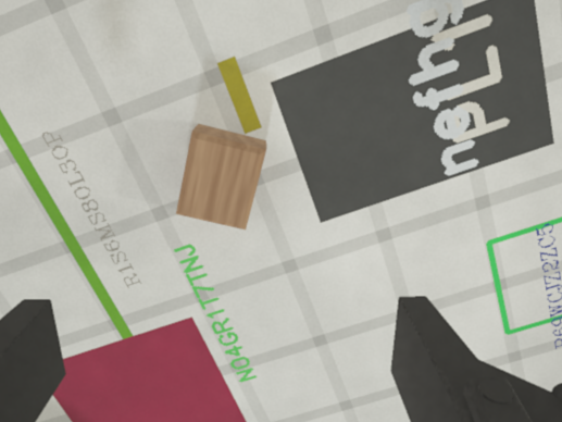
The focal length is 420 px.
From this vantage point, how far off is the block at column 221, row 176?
4.7 in
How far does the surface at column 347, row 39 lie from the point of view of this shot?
4.7 in
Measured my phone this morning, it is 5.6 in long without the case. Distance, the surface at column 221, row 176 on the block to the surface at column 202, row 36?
1.6 in
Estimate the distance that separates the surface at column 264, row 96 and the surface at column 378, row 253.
2.6 in
